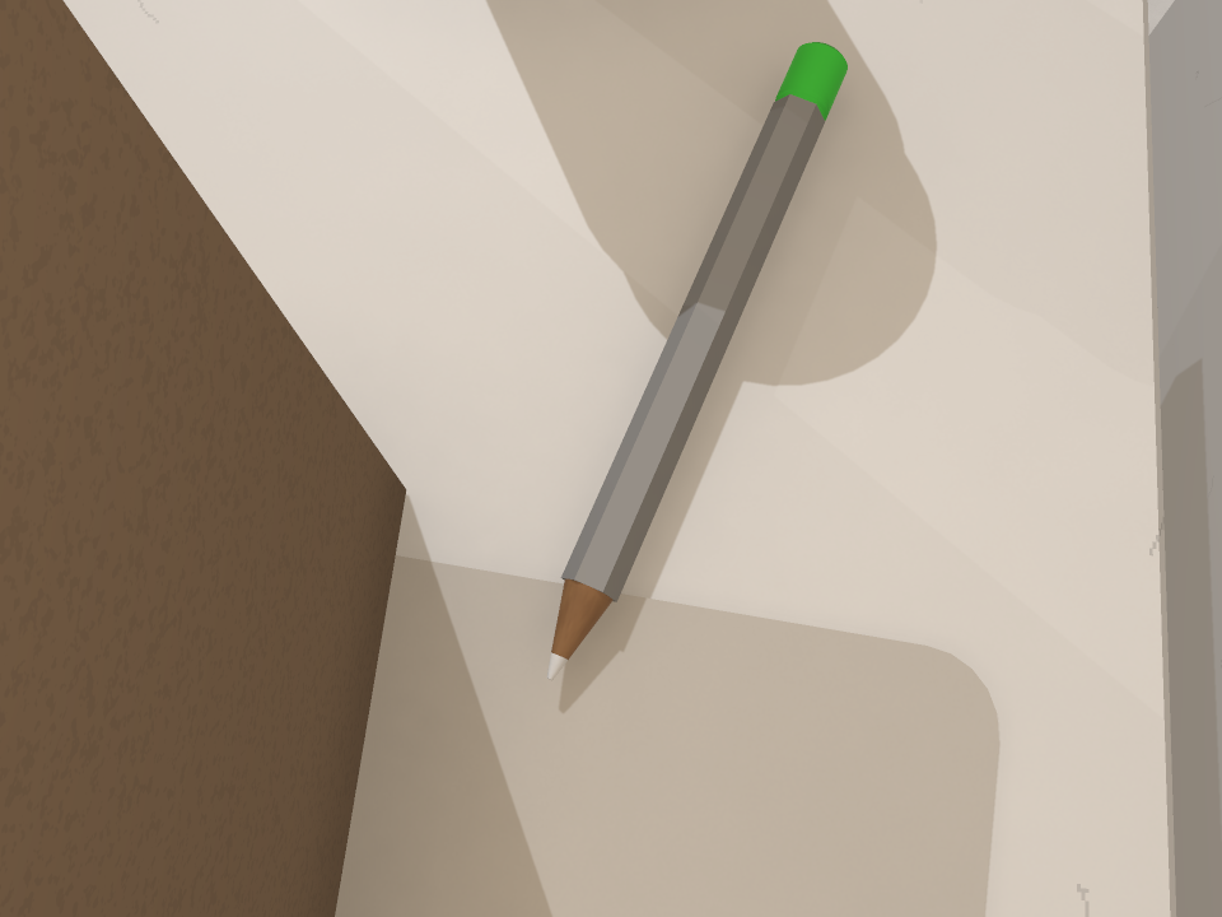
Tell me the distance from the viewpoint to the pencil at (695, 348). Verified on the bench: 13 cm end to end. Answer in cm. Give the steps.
Actual size = 13.0 cm, as given
Opposite edges: (549, 677), (830, 47)
Apparent size = sqrt((830 - 549)**2 + (677 - 47)**2) = 690 px
Focal length ~ 1210 px
Depth = focal length * actual size / apparent size = 1210 * 13.0 / 690 = 22.8 cm
